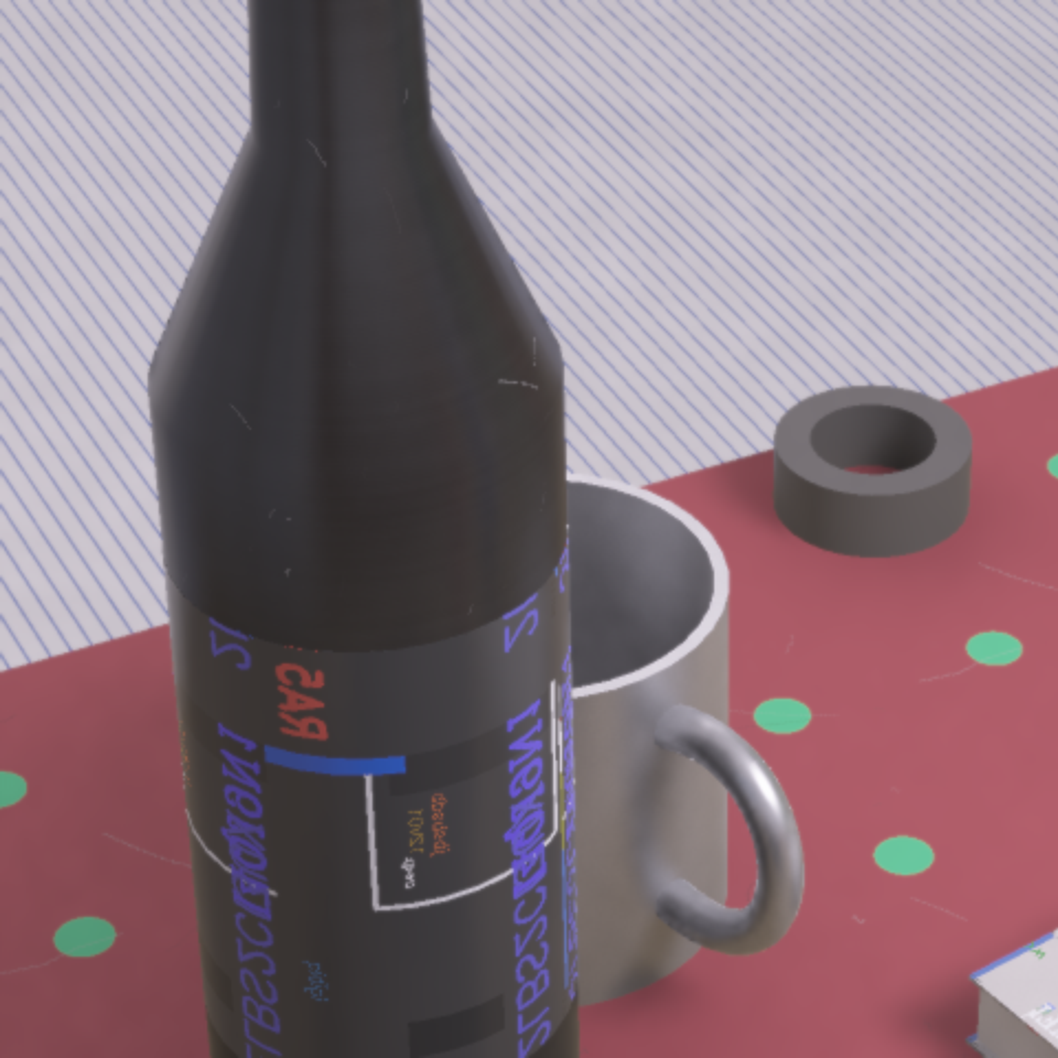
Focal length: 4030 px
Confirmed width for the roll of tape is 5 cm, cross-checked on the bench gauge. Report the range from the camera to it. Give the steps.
Real size: about 5.0 cm (given)
Edge pixels: (774, 471), (970, 471)
Apparent size = 970 - 774 = 196 px
Depth = focal length * real size / apparent size = 4030 * 5.0 / 196 = 102.8 cm
